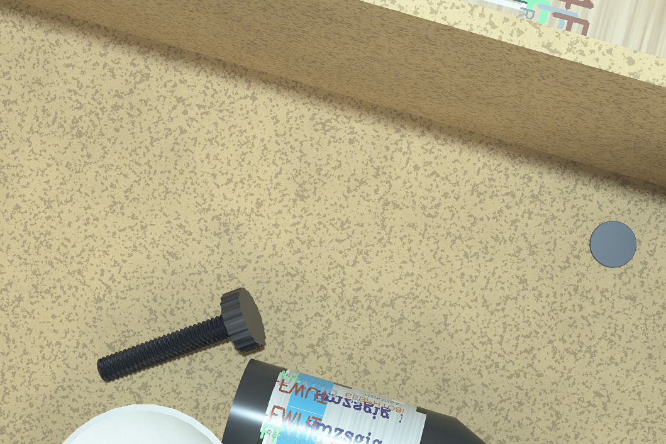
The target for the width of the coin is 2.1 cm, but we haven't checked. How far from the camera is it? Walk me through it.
Physical span: about 2.2 cm
Opposite edges: (589, 244), (636, 244)
Apparent span = 636 - 589 = 47 px
Focal length: about 1310 px
Depth = focal length * physical span / apparent span = 1310 * 2.2 / 47 = 61.3 cm
